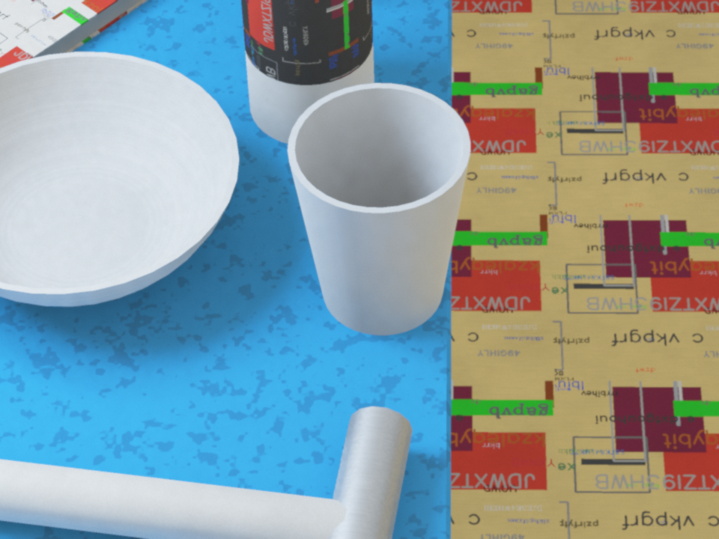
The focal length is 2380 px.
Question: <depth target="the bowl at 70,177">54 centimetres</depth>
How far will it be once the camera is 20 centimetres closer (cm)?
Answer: 34

